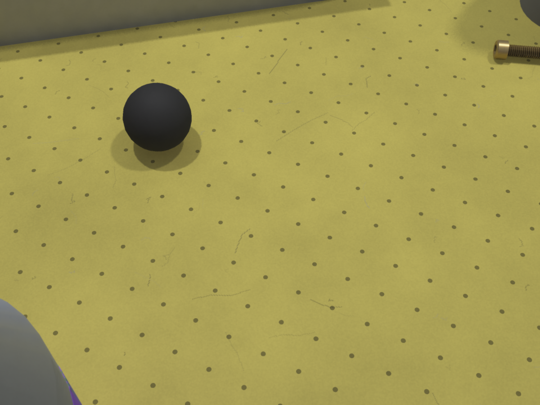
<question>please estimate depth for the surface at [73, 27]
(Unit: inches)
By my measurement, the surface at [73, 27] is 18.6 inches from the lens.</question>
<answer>18.6 inches</answer>
